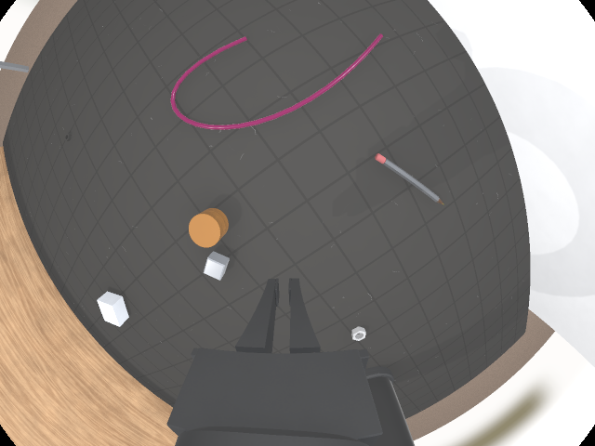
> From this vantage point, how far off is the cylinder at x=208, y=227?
22.3 cm
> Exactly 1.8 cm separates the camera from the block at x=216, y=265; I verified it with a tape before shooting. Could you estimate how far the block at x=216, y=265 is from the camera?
That 1.8 cm doesn't fit this picture. I'd estimate 24.5 cm.
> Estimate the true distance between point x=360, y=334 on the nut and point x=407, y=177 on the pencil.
23.3 cm
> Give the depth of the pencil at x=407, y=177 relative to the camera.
23.5 cm
